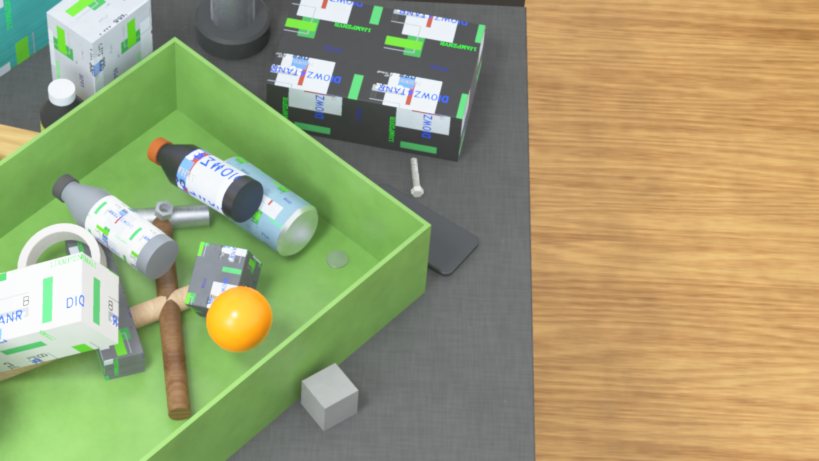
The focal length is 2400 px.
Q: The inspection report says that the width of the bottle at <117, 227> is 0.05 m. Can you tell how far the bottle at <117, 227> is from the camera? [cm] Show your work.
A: Real span = 5.0 cm (given)
Endpoints: (100, 241), (126, 206)
Span in the image = sqrt((126 - 100)^2 + (241 - 206)^2) = 44 px
Distance from the camera = focal length * real span / span in the image = 2400 * 5.0 / 44 = 272.7 cm
